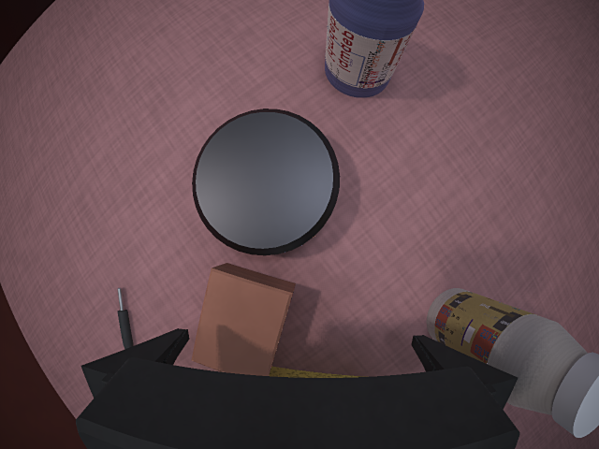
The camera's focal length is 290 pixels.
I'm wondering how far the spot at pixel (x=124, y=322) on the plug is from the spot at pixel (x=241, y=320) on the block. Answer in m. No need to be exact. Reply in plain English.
0.11 m or so.
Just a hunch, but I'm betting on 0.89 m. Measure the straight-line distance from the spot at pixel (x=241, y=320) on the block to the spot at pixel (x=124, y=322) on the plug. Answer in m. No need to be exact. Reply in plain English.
Around 0.11 m, point to point.
